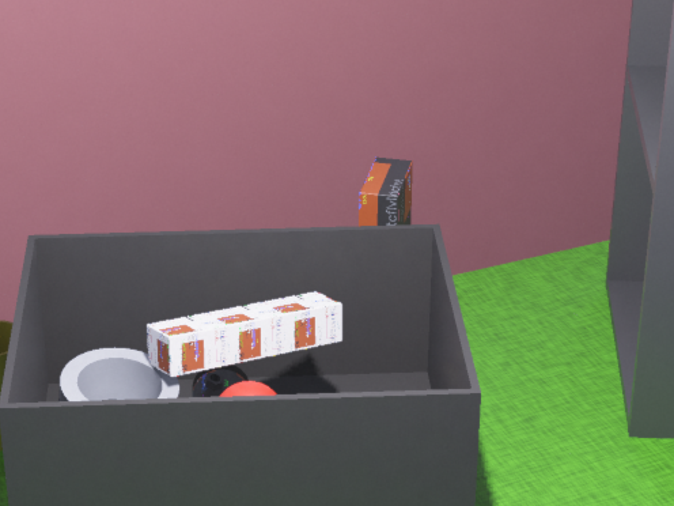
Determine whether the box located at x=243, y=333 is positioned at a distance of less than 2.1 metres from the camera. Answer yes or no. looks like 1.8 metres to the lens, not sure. Yes
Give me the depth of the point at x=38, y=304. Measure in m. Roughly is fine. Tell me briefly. The camera sees the point at x=38, y=304 at a depth of 1.7 metres.
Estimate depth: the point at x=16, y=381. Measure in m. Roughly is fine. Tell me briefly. The distance between the lens and the point at x=16, y=381 is 1.5 metres.
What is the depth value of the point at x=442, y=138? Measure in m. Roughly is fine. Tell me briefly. Relative to the camera, the point at x=442, y=138 sits at a depth of 2.4 metres.
